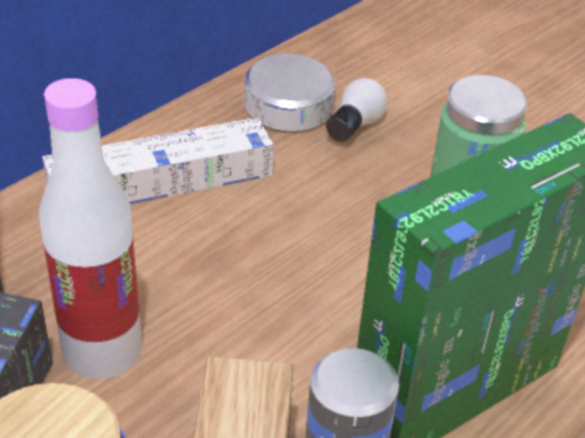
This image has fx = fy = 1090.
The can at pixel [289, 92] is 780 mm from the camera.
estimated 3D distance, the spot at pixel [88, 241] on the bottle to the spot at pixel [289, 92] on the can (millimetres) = 281
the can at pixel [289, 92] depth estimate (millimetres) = 780
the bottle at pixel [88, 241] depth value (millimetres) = 547
